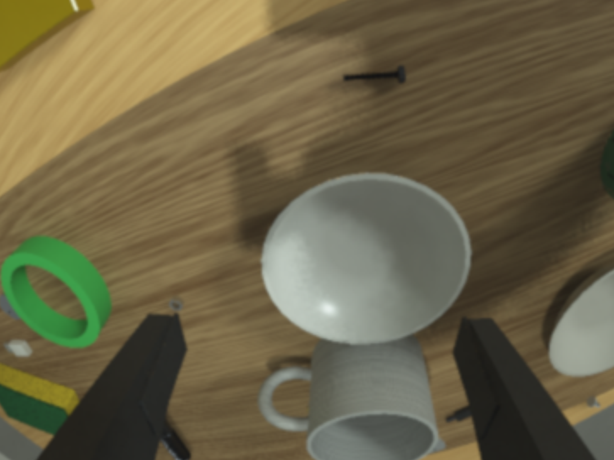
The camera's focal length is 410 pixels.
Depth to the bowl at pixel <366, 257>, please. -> About 26.3 cm.
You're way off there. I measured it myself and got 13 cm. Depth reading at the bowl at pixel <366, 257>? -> Using the given value, 13 cm.
